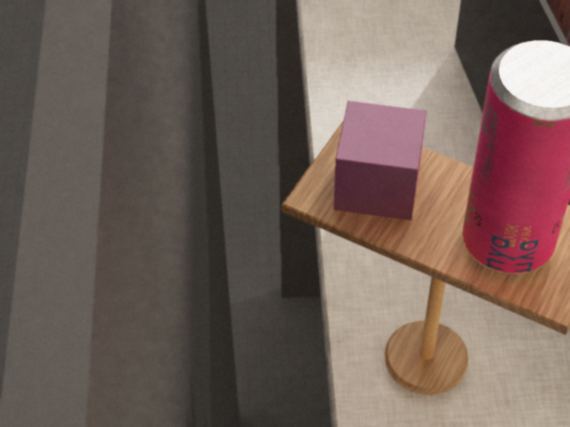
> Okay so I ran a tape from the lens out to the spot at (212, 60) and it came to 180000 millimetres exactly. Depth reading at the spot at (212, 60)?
It looks closer to 2316 millimetres, so I'd double-check that 180000 millimetres.
